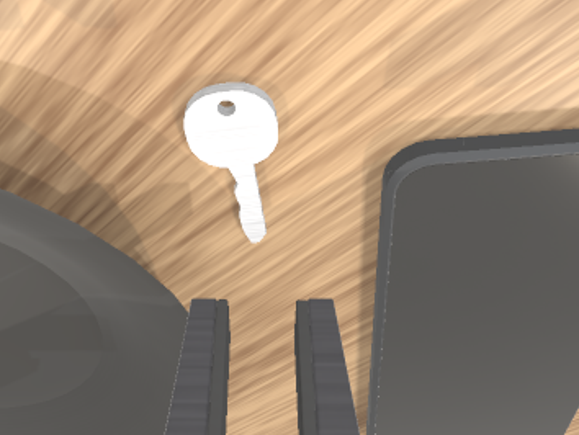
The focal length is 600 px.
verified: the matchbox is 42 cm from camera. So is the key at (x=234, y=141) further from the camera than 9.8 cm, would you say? Yes.
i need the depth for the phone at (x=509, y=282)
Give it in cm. 16.5 cm.
